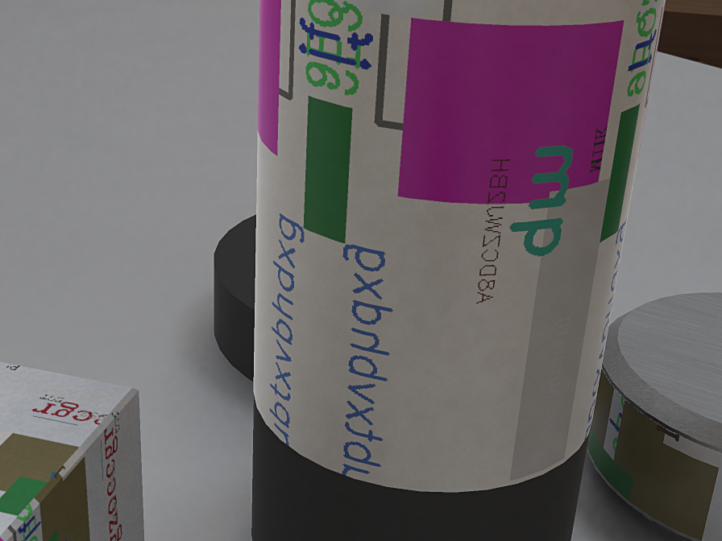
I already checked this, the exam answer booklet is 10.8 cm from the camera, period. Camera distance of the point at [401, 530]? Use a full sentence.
The distance between the lens and the point at [401, 530] is 21.5 cm.
